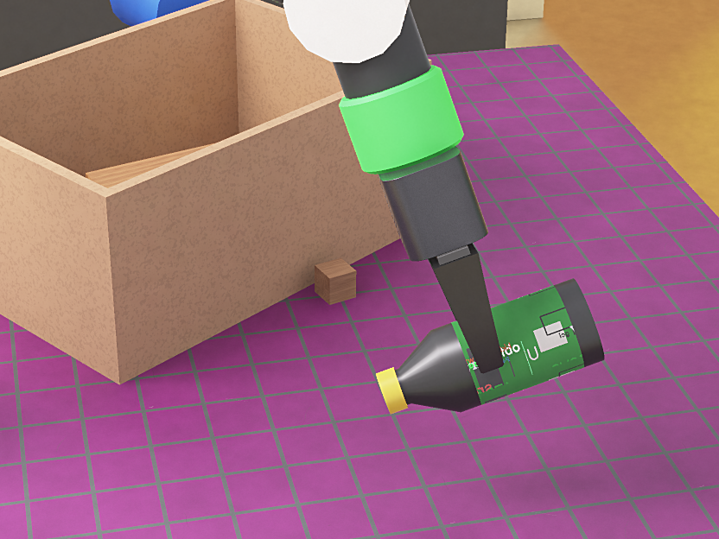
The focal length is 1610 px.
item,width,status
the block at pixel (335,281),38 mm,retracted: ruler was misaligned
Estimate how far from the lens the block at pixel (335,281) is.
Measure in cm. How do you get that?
Real size ≈ 3.6 cm
Opposite edges: (314, 281), (355, 281)
Size in the image = 355 − 314 = 41 px
Distance = focal length × real size / size in the image = 1610 × 3.6 / 41 = 141.4 cm
